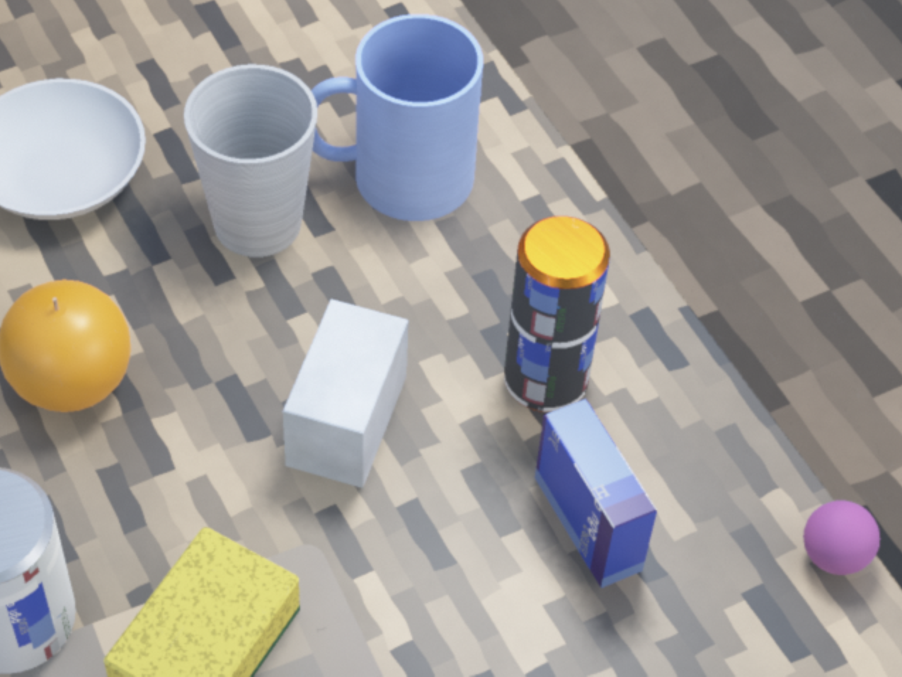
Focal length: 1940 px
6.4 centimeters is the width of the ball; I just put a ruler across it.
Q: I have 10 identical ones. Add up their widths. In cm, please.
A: 64
